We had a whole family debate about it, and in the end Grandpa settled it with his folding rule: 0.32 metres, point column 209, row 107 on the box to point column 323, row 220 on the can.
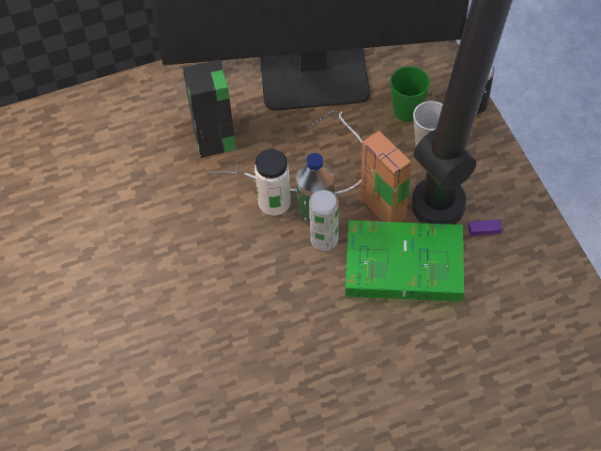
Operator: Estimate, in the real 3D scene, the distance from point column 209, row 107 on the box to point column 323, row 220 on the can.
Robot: 0.32 metres
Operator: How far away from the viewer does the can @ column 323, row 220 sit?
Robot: around 2.02 metres
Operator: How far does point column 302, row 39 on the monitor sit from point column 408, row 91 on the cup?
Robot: around 0.24 metres
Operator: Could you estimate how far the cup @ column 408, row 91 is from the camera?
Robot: around 2.28 metres
